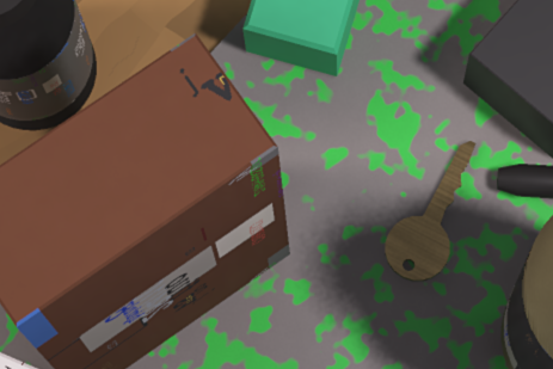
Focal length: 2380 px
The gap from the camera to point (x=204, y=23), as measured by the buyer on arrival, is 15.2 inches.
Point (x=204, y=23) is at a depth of 15.2 inches.
